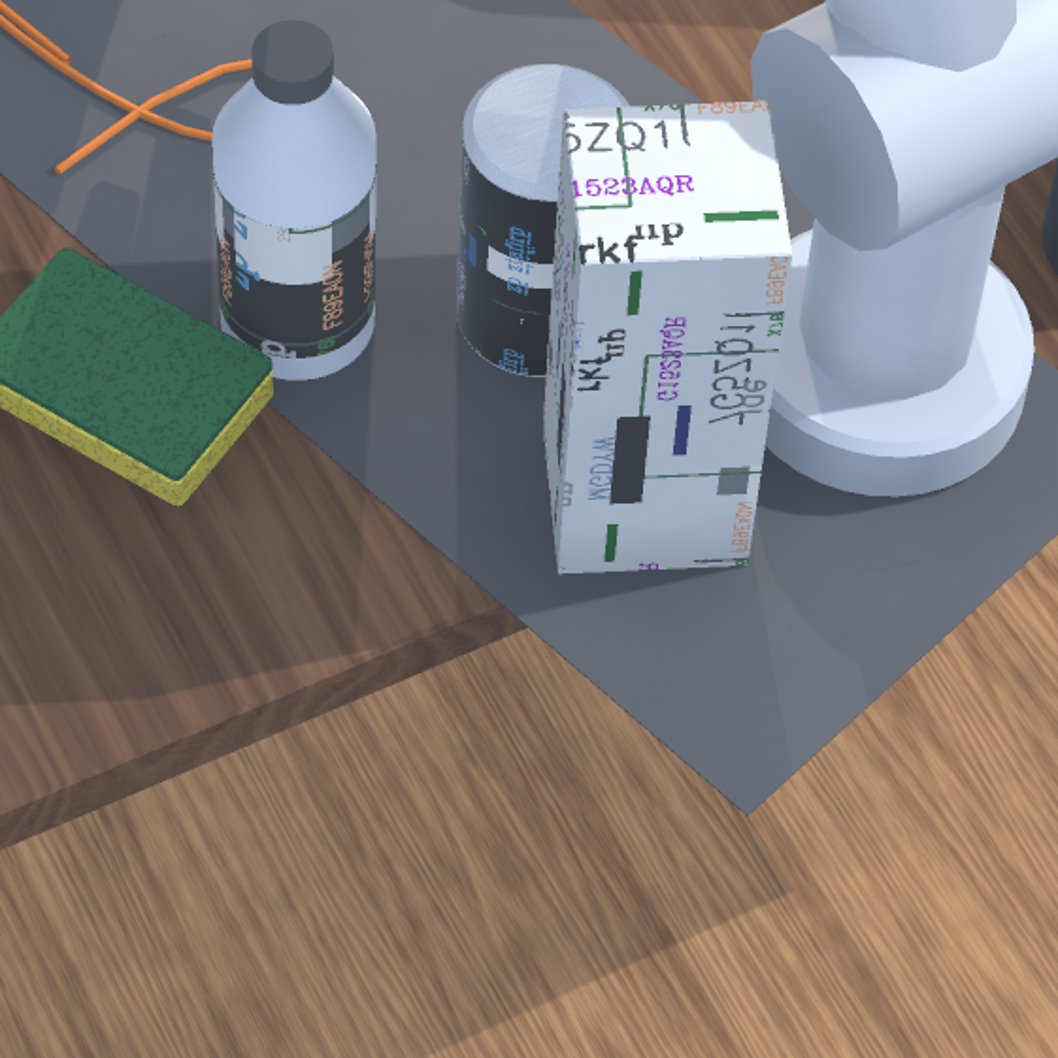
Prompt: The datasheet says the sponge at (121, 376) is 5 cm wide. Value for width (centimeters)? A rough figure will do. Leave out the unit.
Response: 5

